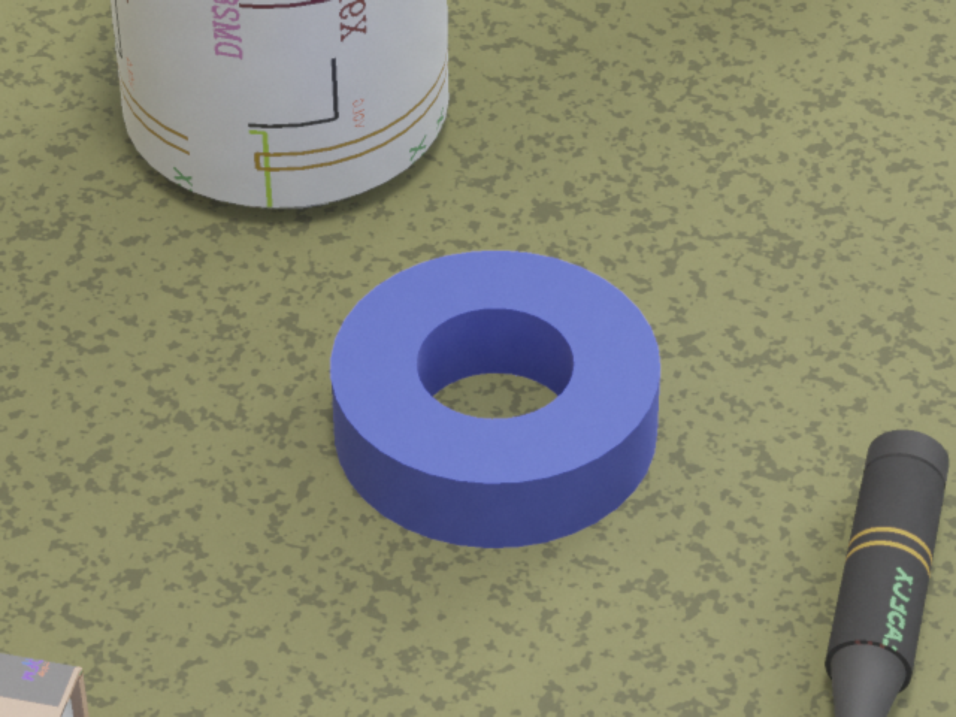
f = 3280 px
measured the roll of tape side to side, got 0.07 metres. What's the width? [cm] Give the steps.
True size ≈ 7.0 cm (from the question)
Answer: 7.0 cm
